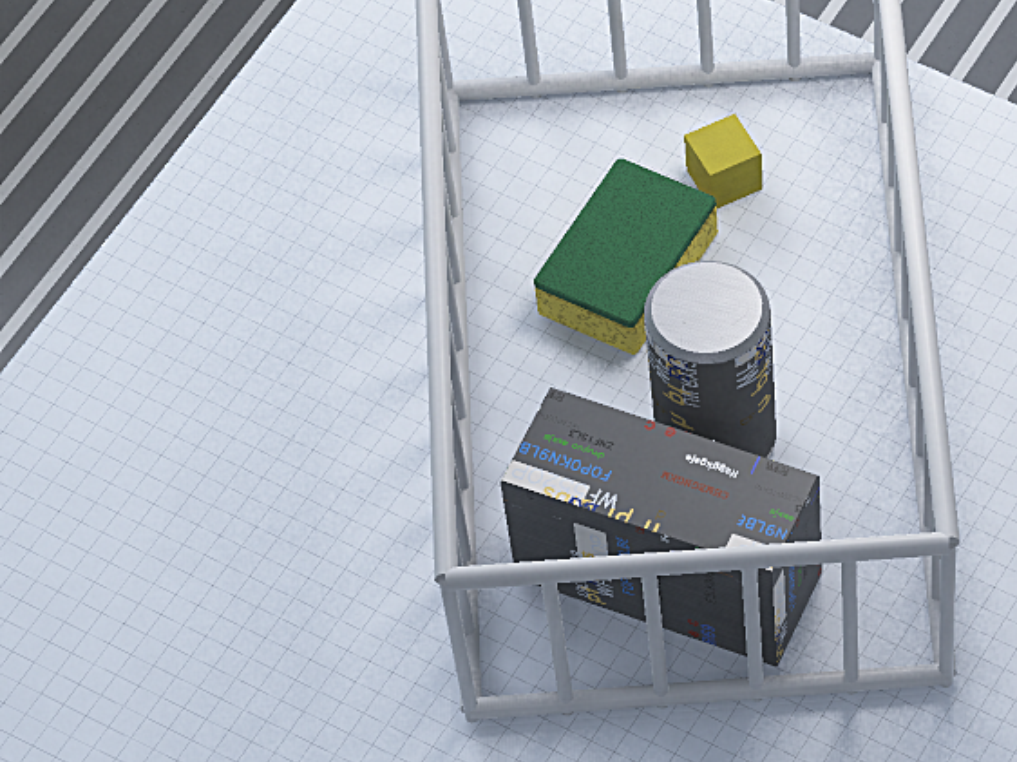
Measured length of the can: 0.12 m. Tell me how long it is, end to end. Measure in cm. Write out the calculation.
Physical size = 12.0 cm, as given
Answer: 12.0 cm
